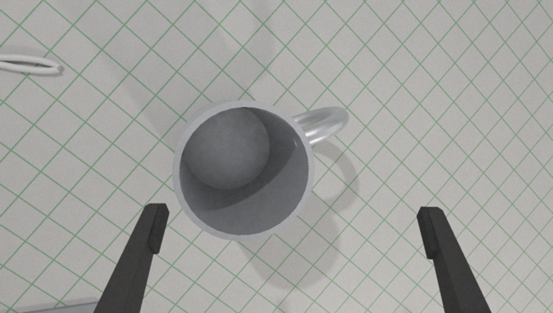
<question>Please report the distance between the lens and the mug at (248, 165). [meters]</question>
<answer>0.271 m</answer>
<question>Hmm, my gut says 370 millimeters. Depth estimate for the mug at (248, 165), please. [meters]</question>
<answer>0.271 m</answer>
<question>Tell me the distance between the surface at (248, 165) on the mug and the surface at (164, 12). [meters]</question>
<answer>0.117 m</answer>
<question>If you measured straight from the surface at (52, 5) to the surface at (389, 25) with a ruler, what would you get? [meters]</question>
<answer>0.228 m</answer>
